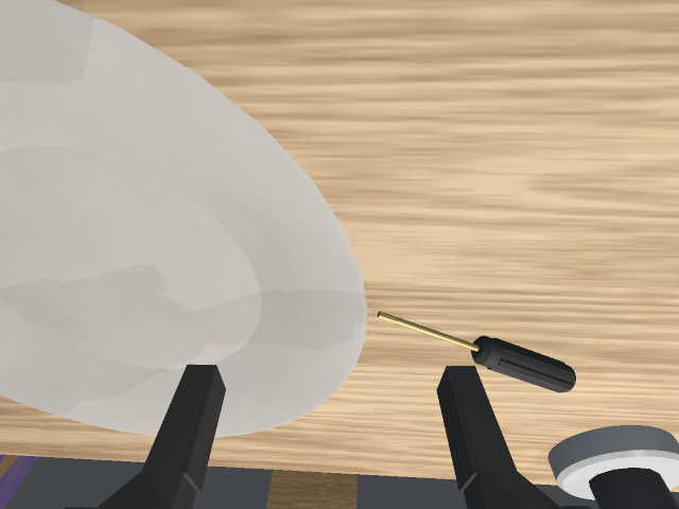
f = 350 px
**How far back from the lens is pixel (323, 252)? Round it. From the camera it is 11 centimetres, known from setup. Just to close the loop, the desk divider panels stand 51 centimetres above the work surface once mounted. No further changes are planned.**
11 centimetres.

